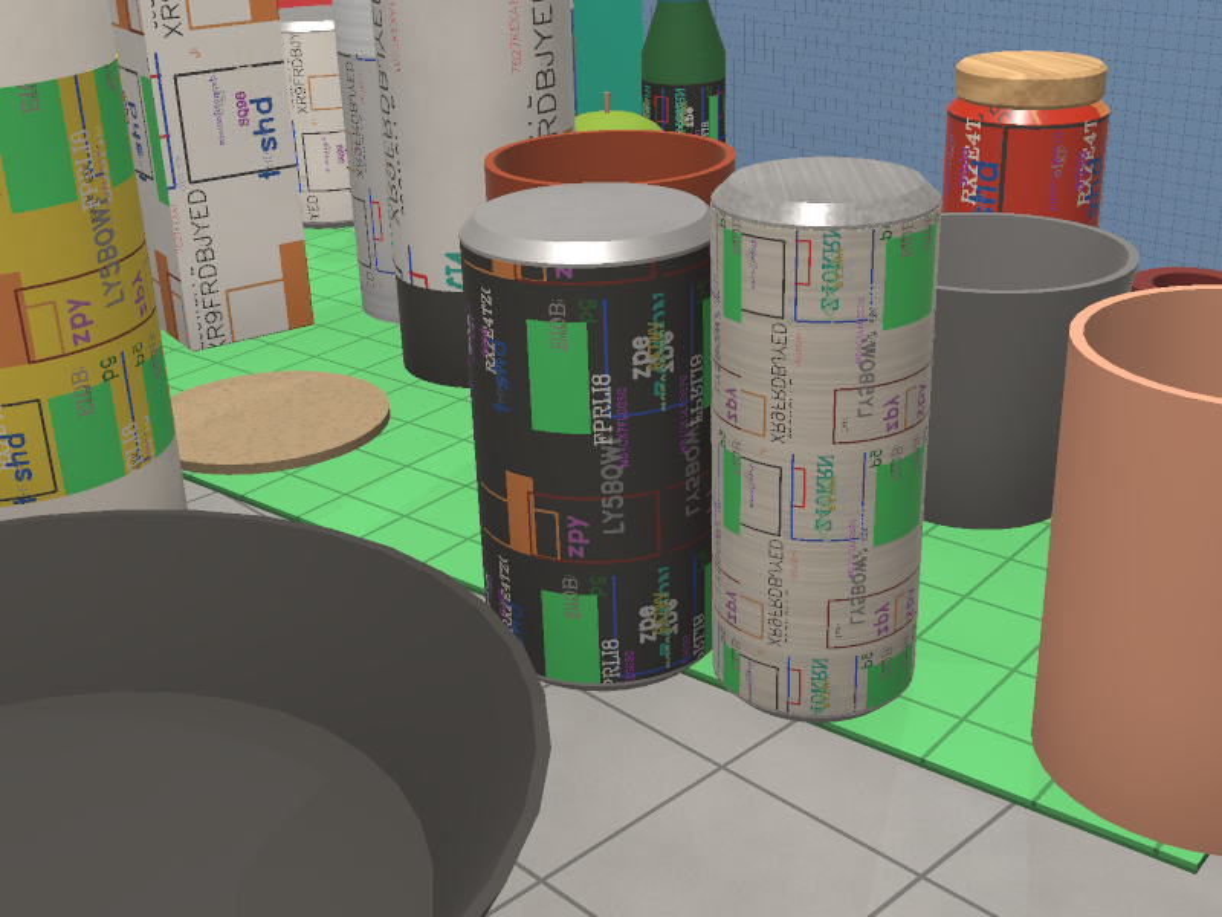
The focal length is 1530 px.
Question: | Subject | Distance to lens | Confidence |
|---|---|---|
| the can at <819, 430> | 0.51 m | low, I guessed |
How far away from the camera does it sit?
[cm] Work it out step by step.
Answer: Real size: about 5.1 cm
Edge pixels: (712, 440), (926, 440)
Size in pixels = 926 - 712 = 214 px
Depth = focal length * real size / size in pixels = 1530 * 5.1 / 214 = 36.5 cm
